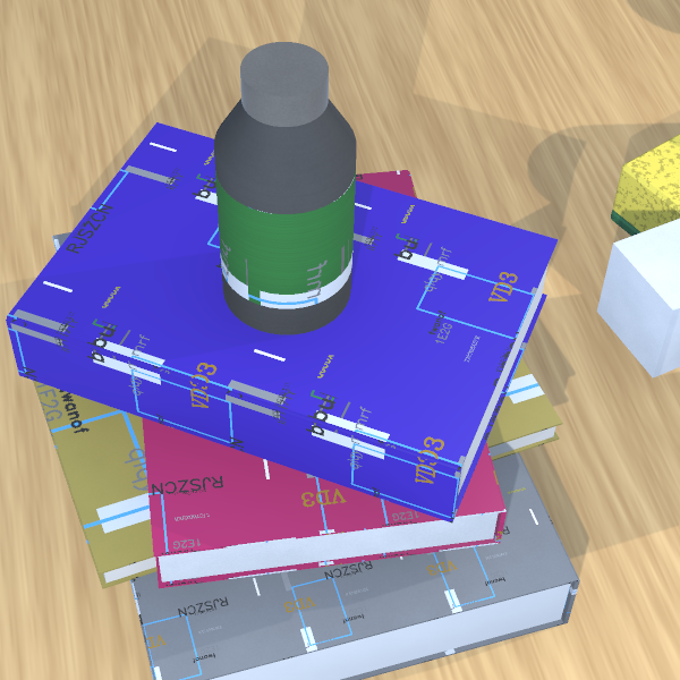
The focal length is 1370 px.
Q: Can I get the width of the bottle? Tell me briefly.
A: Around 4.9 cm, I'd say.
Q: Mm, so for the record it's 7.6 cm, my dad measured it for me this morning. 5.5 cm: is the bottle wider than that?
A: yes
